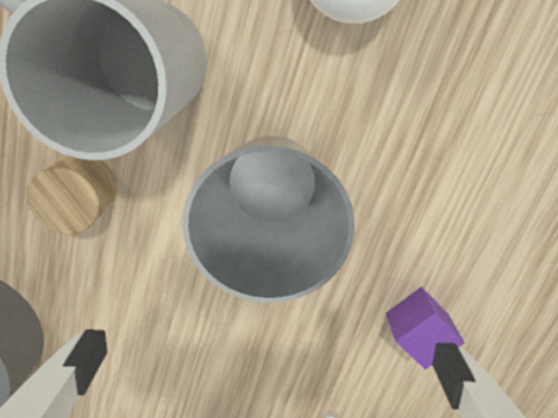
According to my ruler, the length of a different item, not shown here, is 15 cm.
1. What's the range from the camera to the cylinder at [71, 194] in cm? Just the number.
27.5
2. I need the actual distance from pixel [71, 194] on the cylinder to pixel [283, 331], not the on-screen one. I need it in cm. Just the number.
17.8
